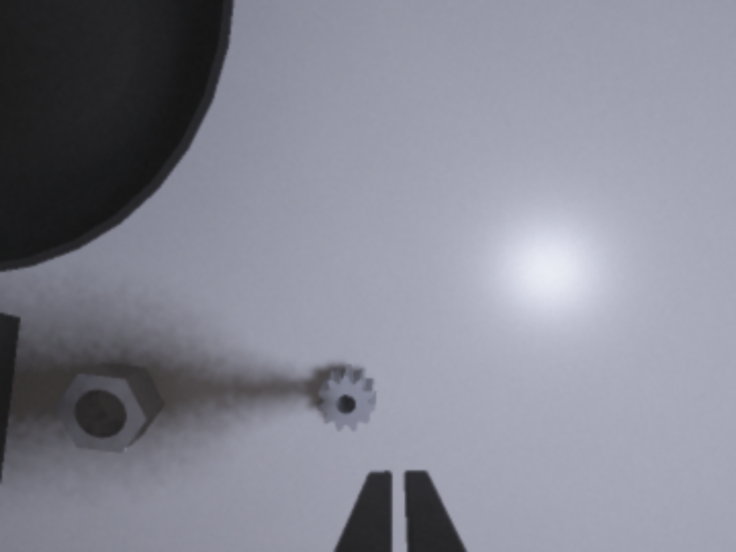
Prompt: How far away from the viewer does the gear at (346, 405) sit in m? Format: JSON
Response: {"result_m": 0.205}

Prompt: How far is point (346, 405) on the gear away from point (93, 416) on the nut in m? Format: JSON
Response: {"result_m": 0.109}

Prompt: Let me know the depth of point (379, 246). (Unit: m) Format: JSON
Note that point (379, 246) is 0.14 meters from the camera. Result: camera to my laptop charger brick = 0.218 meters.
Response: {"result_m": 0.14}

